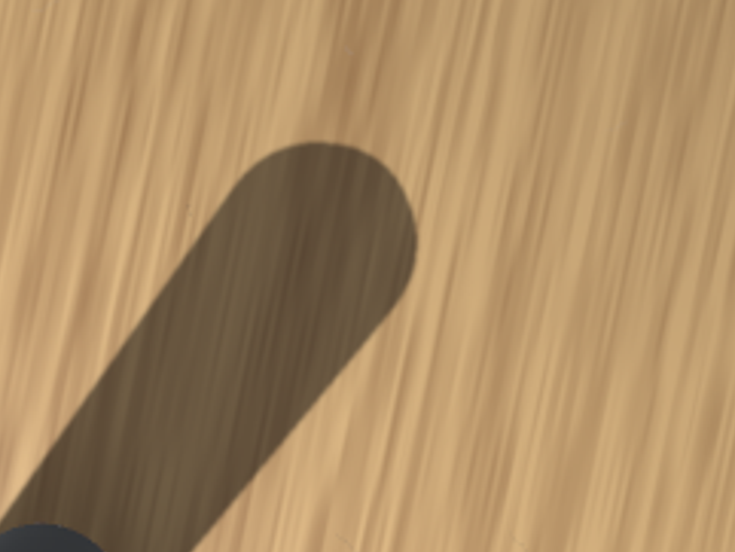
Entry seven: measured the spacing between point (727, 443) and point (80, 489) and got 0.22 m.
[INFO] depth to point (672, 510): 0.38 m
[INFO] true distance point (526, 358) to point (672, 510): 0.07 m
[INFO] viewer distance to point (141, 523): 0.35 m
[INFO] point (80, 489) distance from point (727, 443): 0.22 m
